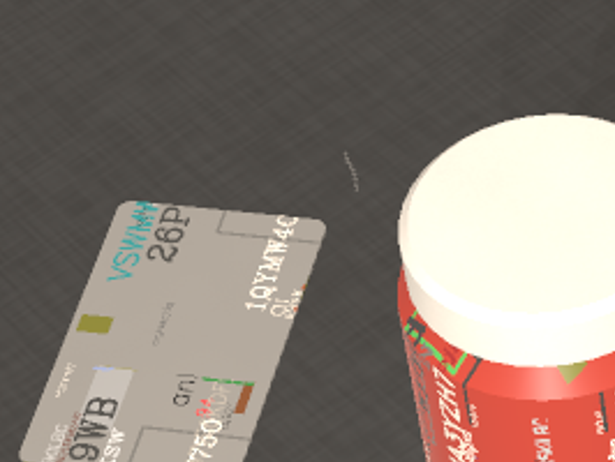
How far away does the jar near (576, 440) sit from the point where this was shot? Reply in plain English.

Around 833 millimetres.

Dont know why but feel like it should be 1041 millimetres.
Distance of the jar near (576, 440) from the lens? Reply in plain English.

833 millimetres, roughly.

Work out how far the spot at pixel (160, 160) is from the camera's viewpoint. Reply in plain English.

Depth: 1071 millimetres.

